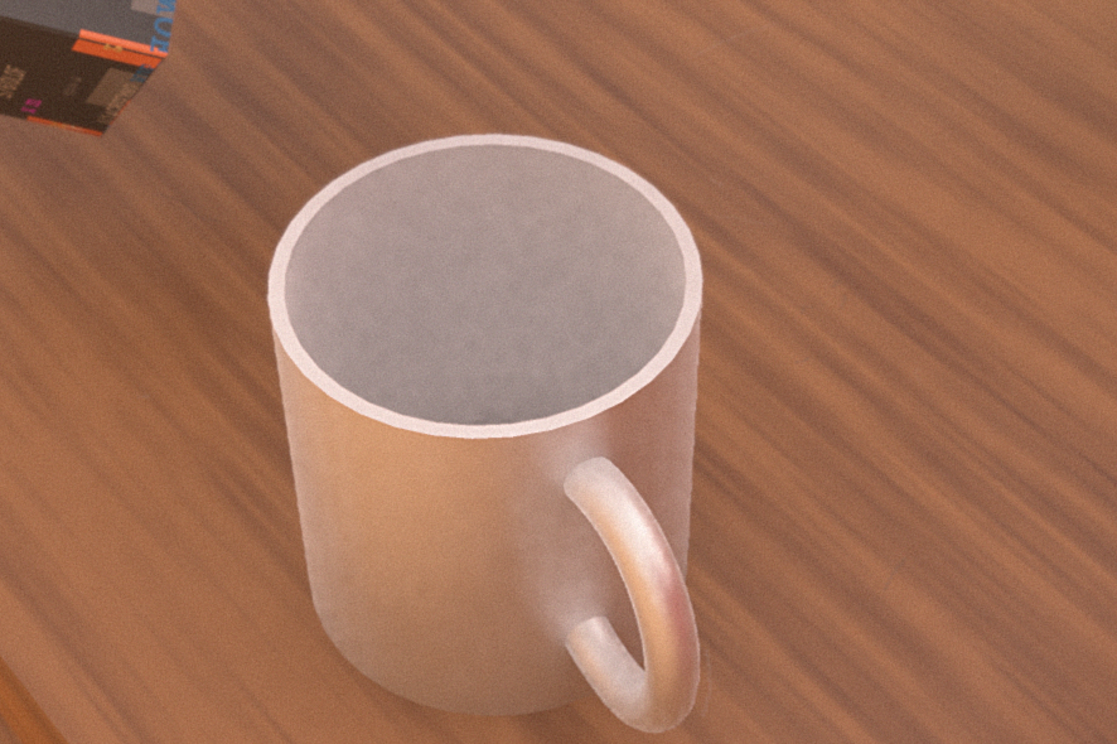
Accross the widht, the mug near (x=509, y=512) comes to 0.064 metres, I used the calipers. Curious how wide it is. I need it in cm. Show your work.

True span ≈ 6.4 cm, as given
No estimate is needed, so the answer is 6.4 cm.
